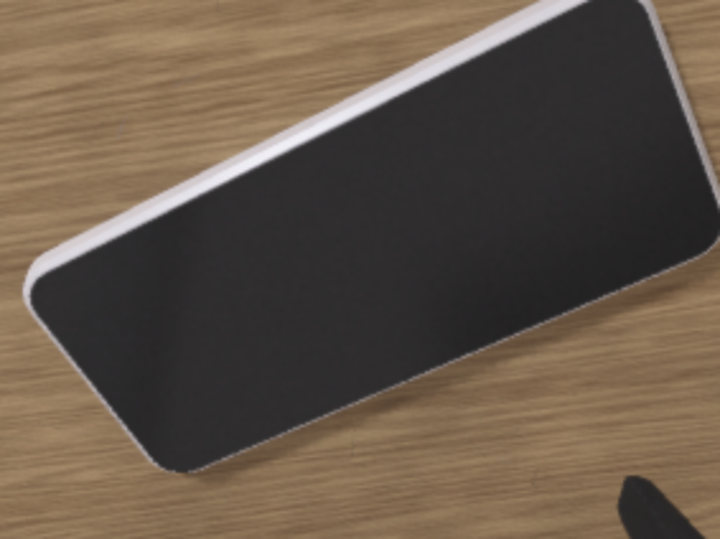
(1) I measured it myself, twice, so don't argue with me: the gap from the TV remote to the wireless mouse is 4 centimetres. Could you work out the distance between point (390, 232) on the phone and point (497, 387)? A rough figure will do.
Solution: Straight line: 6 centimetres.
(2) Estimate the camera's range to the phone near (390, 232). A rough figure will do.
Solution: It's 21 centimetres away.
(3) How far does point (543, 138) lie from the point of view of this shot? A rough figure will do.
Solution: It's about 20 centimetres away.
